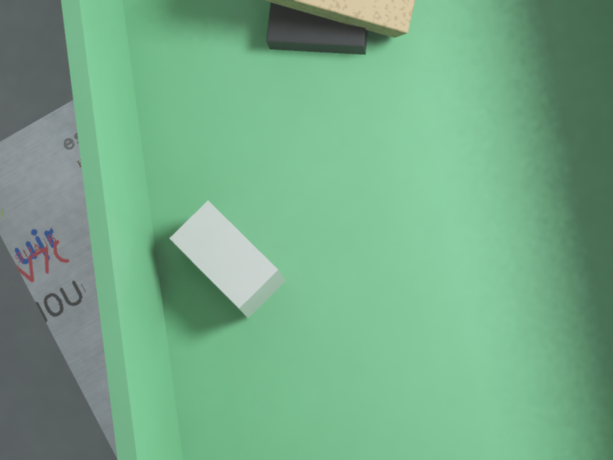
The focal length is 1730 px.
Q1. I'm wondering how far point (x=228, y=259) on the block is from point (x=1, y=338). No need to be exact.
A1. About 0.2m apart.

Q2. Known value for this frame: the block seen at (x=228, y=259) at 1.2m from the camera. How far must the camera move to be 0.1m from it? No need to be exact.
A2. Going by the figure you gave, it's 1.1m.

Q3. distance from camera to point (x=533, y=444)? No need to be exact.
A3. It's 1.2m away.

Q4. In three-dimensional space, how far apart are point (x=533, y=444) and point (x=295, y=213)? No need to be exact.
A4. It comes to 0.2m.

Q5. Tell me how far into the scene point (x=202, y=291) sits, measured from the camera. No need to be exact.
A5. 1.2m from the camera.

